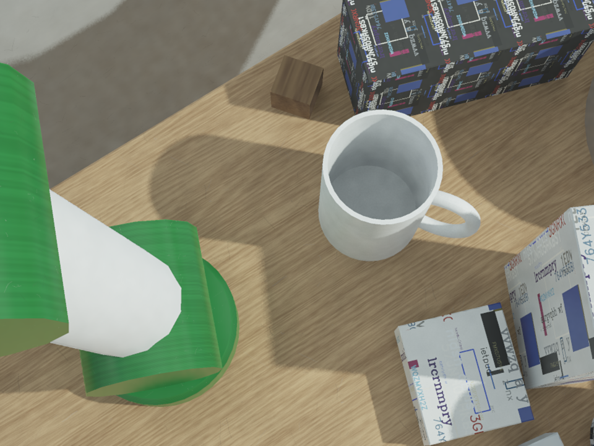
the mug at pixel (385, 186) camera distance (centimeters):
69
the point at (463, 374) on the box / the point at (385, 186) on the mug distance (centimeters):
15
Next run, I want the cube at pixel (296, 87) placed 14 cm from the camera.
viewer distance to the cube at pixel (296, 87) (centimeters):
68
